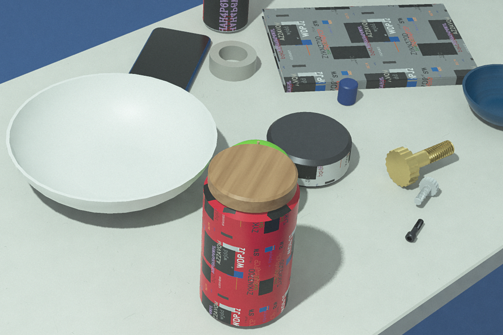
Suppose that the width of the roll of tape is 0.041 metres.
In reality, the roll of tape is 0.041 metres wide.
